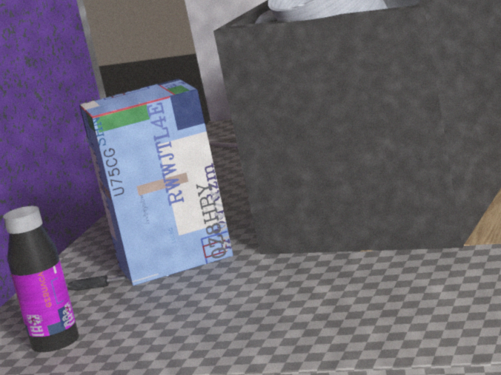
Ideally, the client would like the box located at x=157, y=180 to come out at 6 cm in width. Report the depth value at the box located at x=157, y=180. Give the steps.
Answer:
Real span ~ 11.0 cm
Endpoints: (102, 195), (213, 168)
Apparent span = sqrt((213 - 102)**2 + (195 - 168)**2) = 114 px
Focal length ~ 1280 px
Depth = focal length * real span / apparent span = 1280 * 11.0 / 114 = 123.5 cm
